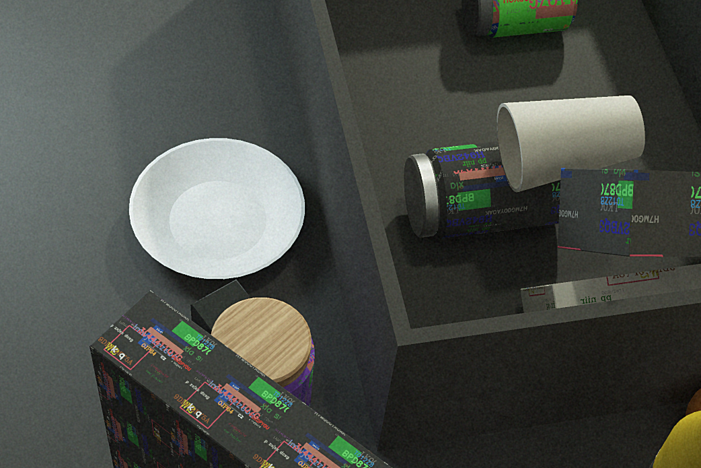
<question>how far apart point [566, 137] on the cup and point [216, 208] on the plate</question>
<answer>32.5 cm</answer>
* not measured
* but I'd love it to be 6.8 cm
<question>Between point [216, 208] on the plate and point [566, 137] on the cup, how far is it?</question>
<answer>32.5 cm</answer>
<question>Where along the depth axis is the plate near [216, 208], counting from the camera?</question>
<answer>116.3 cm</answer>
